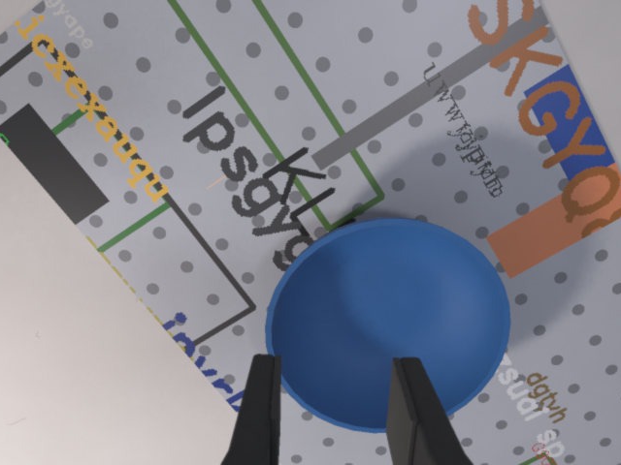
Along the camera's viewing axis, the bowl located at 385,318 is 28.9 centimetres out.
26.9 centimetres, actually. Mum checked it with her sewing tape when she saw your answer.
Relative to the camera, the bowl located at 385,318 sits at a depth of 26.9 centimetres.
